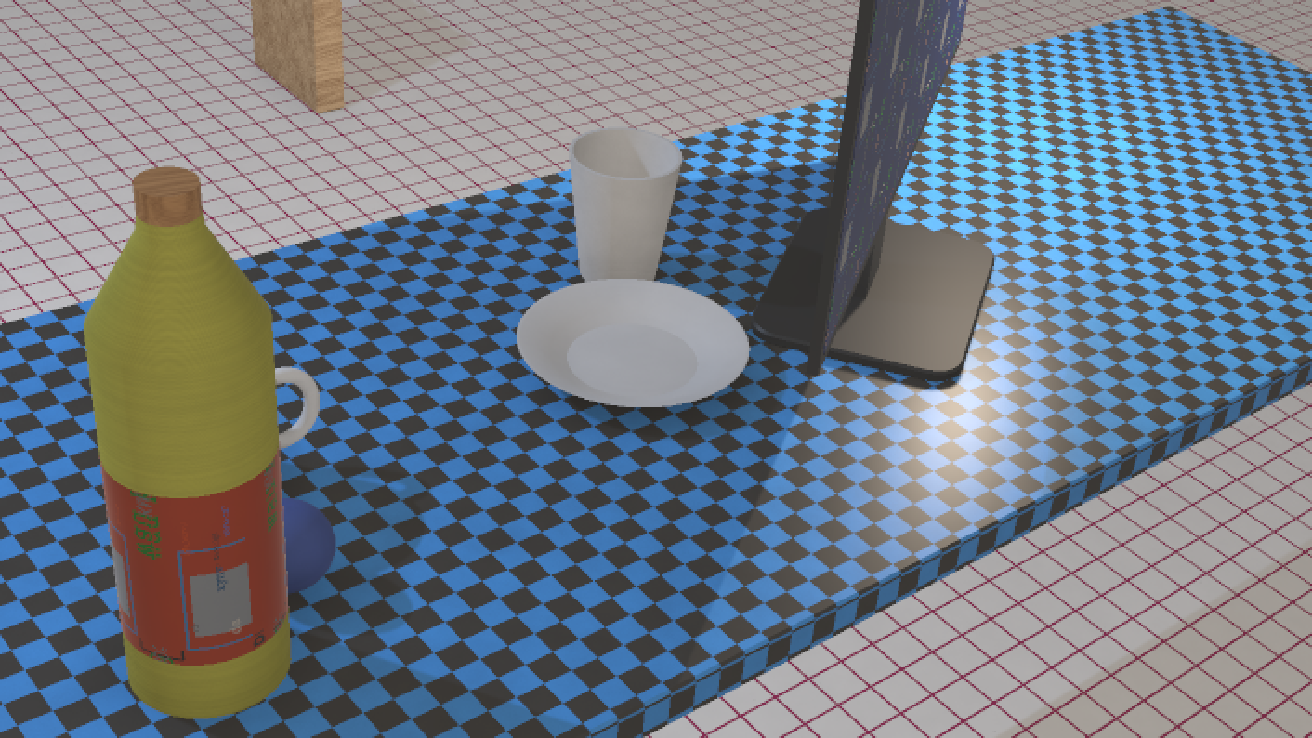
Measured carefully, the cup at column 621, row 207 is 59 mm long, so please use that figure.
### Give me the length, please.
59 mm, going by the figure you gave.

